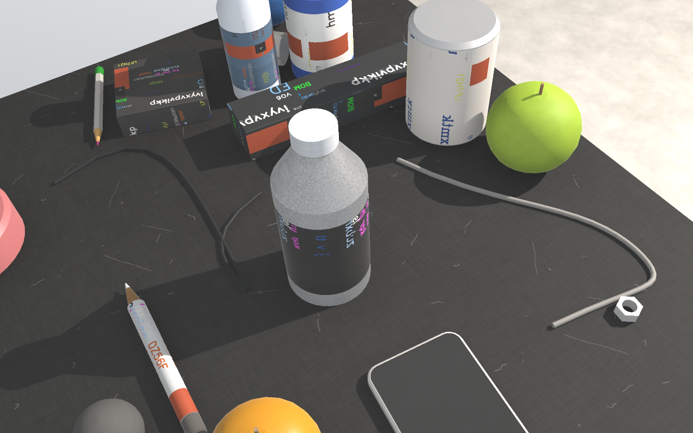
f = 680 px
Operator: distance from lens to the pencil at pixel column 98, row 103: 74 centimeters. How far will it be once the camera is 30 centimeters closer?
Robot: 44 centimeters
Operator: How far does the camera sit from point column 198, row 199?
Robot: 64.8 centimeters
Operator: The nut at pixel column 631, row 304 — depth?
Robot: 55.1 centimeters
